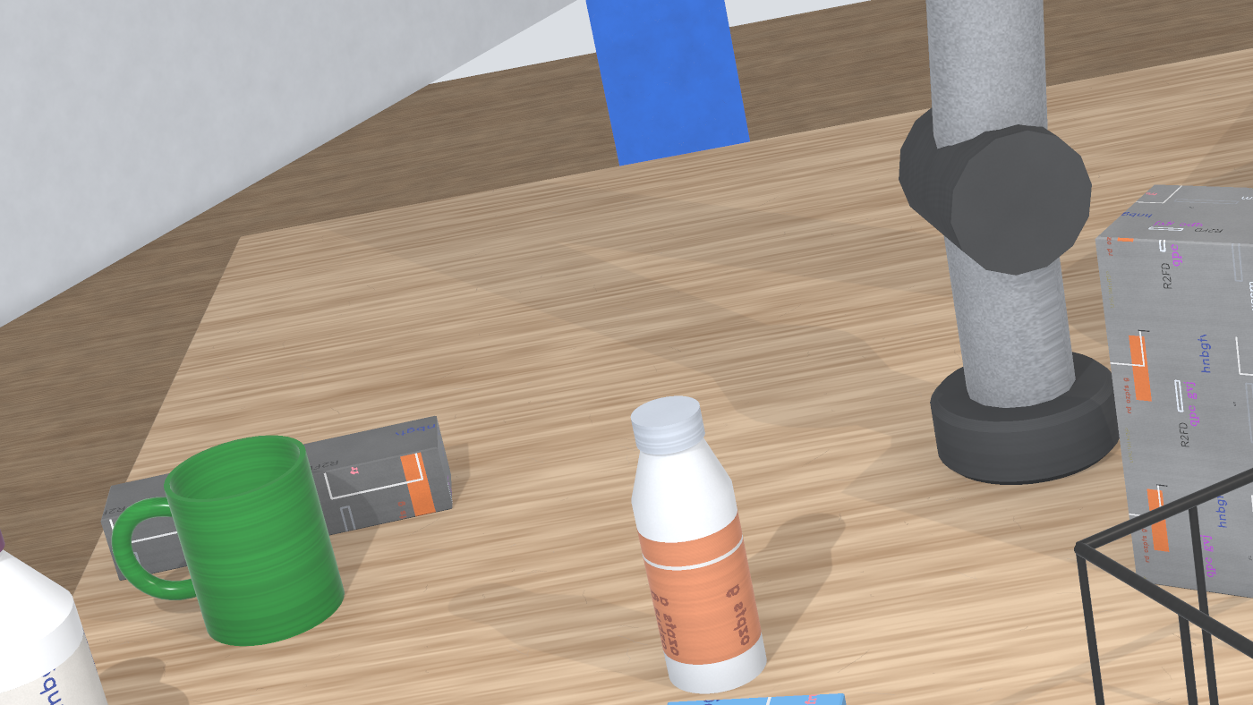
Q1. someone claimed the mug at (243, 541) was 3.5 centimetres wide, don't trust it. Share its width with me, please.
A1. roughly 10.8 centimetres

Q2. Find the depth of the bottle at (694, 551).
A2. roughly 96.8 centimetres

